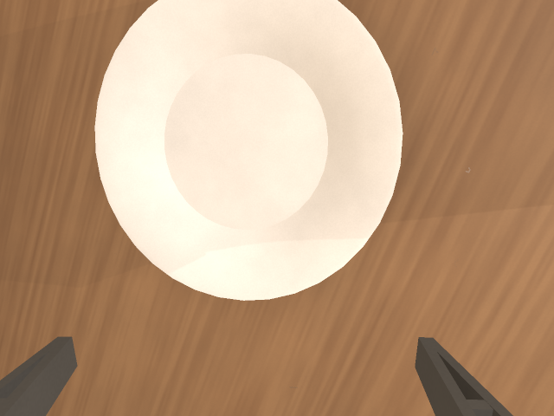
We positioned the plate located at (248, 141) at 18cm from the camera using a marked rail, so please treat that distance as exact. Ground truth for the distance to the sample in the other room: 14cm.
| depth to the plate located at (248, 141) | 18cm |
